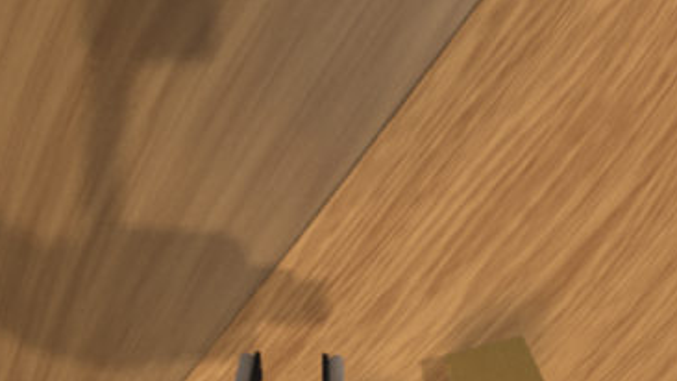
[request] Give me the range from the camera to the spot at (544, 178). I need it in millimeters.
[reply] 173
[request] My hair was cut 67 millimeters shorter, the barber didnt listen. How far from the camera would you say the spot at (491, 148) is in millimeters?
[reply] 169
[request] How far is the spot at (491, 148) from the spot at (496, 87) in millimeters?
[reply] 21
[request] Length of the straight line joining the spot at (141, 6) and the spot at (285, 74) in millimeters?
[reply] 55
